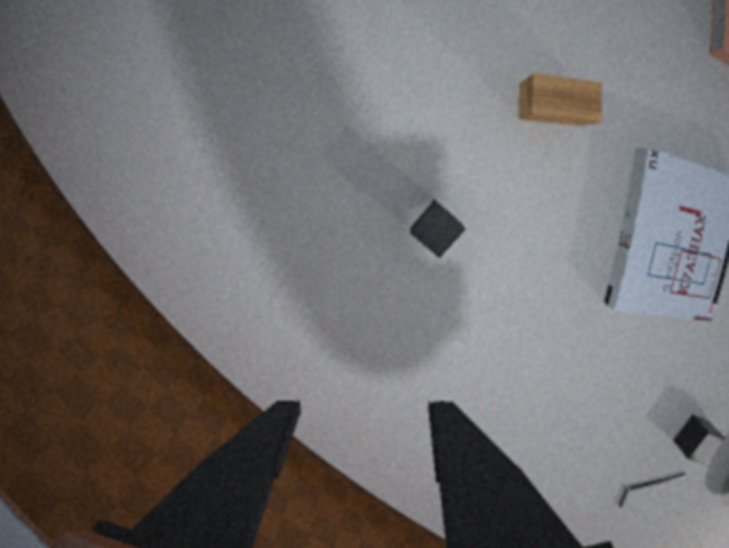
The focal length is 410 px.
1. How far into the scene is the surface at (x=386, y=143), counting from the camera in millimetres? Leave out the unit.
278
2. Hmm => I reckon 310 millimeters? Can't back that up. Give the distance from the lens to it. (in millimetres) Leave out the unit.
278
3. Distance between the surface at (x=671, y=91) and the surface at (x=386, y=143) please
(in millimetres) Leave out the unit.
235
